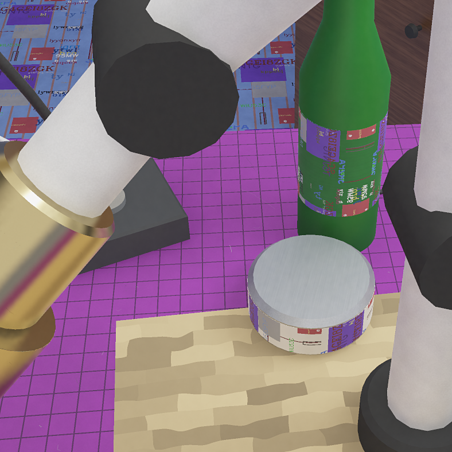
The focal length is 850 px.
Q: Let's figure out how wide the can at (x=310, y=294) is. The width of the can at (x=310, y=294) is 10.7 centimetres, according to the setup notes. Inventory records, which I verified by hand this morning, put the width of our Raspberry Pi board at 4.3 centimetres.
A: 10.7 centimetres
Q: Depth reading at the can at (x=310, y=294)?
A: 72.2 centimetres
